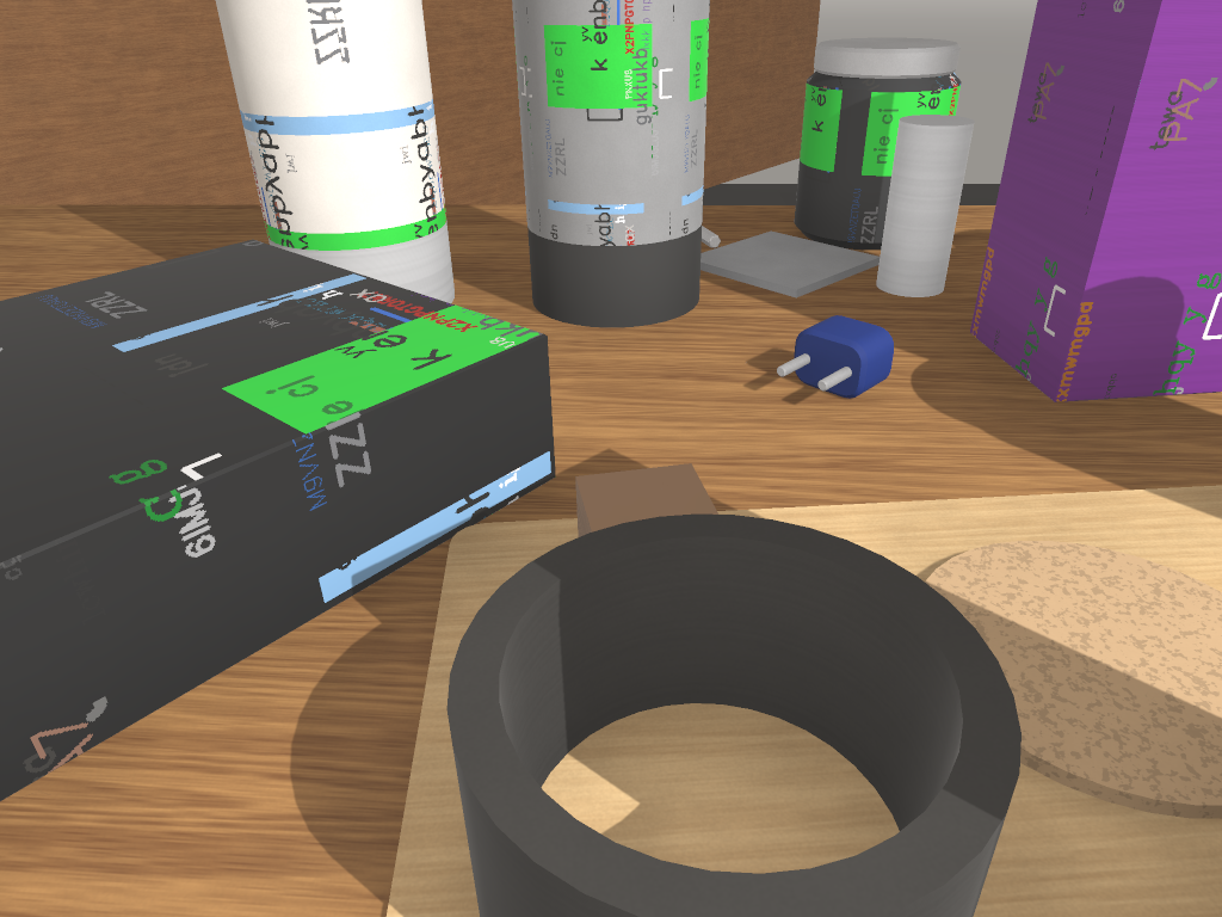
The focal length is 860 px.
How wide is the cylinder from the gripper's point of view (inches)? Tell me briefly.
1.3 in, roughly.
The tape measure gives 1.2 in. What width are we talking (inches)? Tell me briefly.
1.2 in wide.
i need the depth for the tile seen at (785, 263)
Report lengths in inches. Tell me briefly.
The depth is 17.2 in.
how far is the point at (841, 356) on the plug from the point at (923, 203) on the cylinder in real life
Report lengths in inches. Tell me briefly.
Straight line: 4.8 in.
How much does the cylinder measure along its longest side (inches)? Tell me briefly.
3.1 in.
